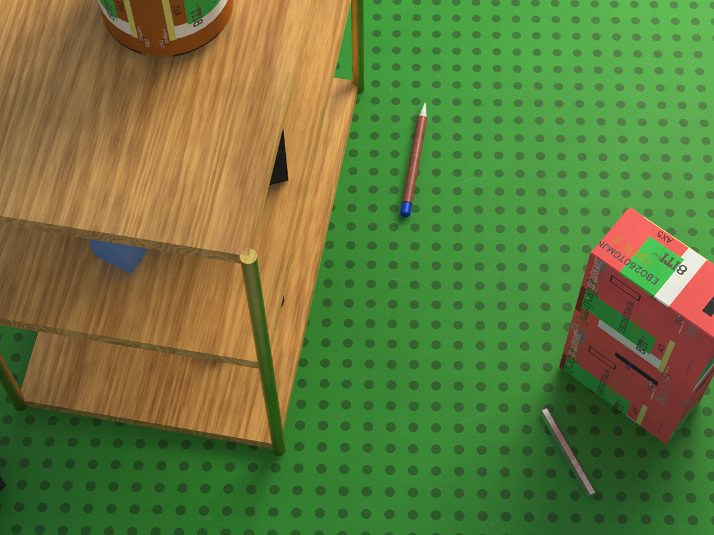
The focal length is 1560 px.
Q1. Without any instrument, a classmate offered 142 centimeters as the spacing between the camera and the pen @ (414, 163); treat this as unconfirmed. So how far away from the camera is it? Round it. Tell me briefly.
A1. The depth of the pen @ (414, 163) is 116 centimeters.

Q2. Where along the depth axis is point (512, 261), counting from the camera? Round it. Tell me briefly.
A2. The distance from the camera to point (512, 261) is 113 centimeters.

